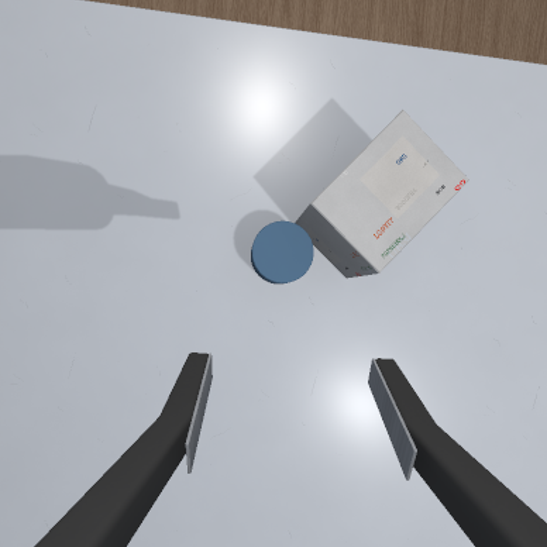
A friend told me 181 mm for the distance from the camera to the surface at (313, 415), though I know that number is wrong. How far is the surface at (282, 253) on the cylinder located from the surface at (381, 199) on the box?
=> about 80 mm
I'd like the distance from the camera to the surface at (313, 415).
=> about 306 mm
